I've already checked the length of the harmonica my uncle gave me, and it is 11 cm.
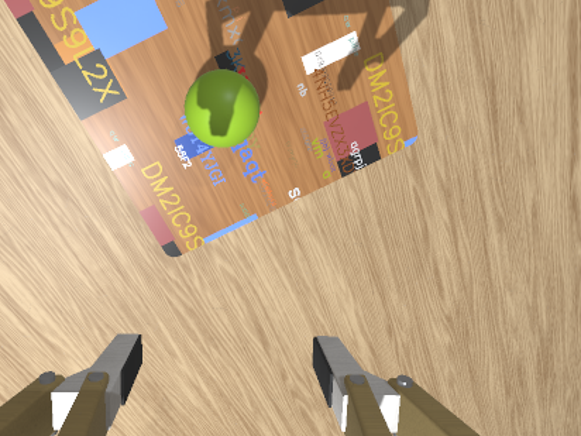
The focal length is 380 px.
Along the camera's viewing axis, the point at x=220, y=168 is 33 cm out.
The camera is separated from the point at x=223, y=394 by 45 cm.
